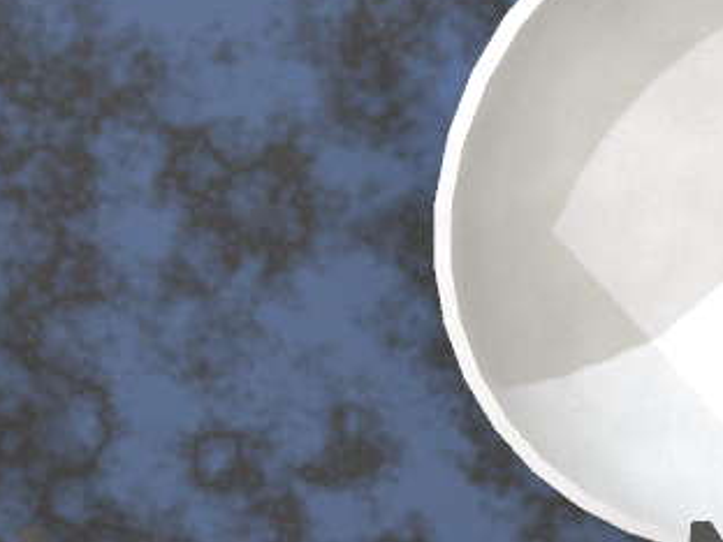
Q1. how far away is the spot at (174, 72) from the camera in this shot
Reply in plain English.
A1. 280 millimeters.

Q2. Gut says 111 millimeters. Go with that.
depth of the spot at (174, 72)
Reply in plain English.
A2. 280 millimeters from the camera.

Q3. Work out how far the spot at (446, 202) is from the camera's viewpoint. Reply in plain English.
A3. It's about 243 millimeters away.

